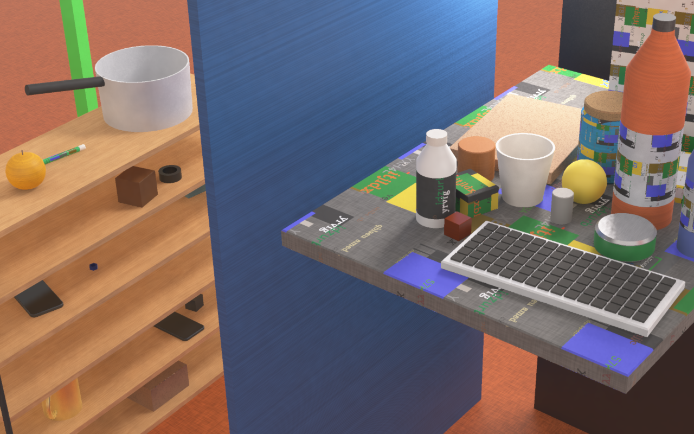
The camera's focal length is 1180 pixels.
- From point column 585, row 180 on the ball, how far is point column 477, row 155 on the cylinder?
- 17 centimetres
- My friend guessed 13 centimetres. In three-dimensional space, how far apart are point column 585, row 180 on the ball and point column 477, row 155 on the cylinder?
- 17 centimetres
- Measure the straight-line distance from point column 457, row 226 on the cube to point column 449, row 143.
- 31 centimetres
